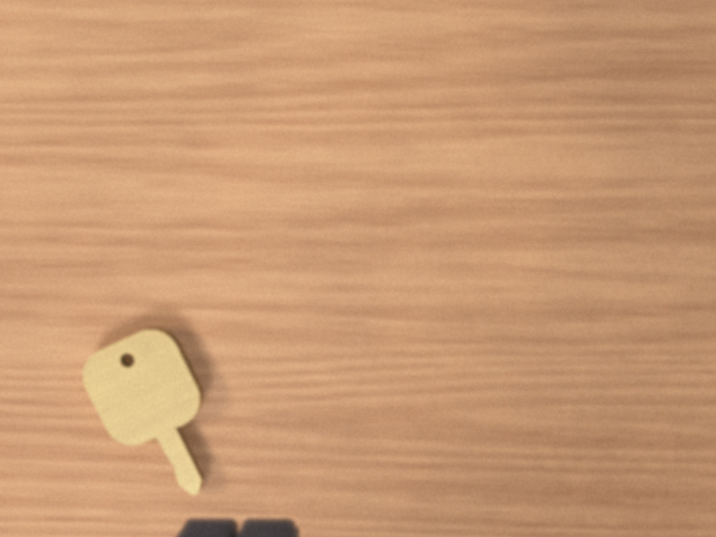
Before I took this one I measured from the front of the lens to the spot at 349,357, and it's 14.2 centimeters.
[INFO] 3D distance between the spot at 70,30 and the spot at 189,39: 2.4 centimeters
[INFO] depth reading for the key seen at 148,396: 14.2 centimeters
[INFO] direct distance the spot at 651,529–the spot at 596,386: 3.3 centimeters
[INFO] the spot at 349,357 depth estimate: 14.2 centimeters
